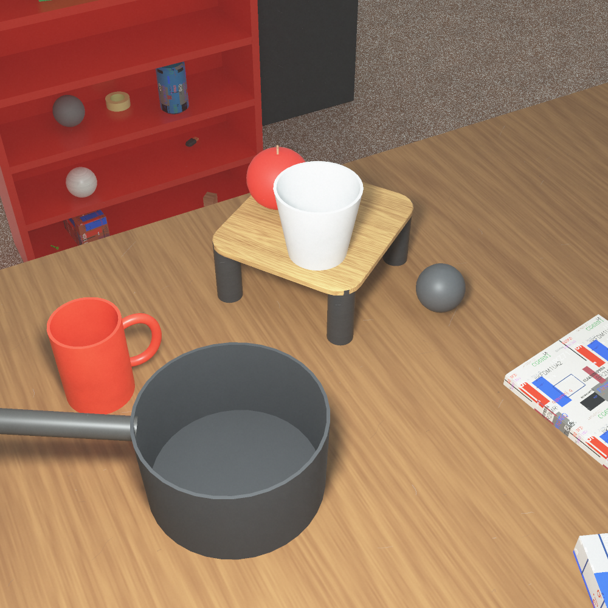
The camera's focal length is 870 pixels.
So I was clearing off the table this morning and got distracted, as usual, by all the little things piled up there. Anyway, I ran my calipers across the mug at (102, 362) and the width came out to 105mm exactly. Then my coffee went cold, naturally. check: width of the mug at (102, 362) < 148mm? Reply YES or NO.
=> YES
